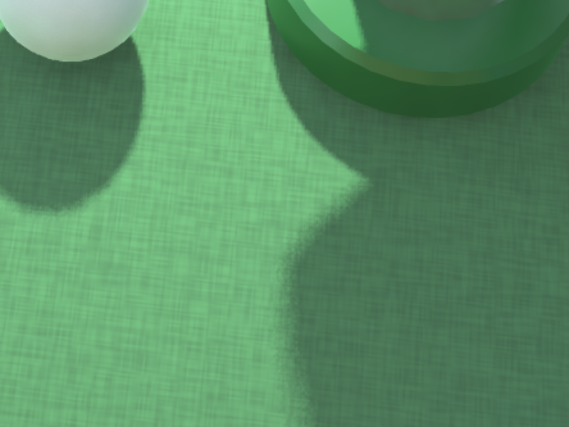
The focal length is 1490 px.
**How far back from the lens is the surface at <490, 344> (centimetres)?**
60.1 cm.

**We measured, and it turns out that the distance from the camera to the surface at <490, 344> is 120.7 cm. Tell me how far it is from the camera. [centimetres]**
120.7 cm.

